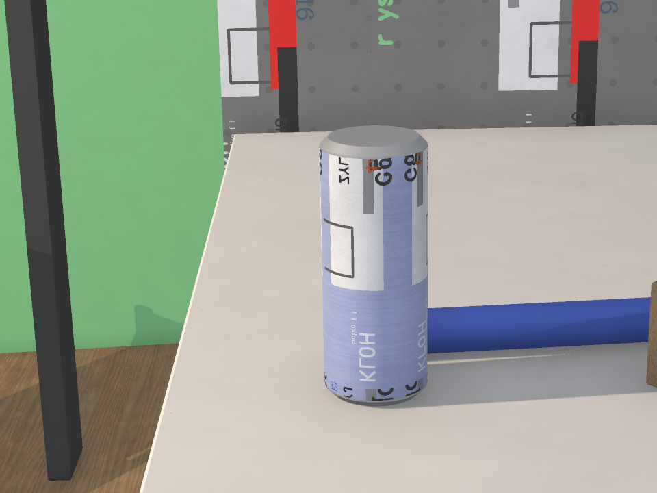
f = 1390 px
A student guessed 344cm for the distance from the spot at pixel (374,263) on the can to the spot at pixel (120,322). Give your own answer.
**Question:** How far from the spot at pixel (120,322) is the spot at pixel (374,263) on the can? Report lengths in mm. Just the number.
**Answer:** 2672

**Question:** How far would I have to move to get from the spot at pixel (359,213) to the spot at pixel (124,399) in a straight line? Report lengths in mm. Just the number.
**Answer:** 2417

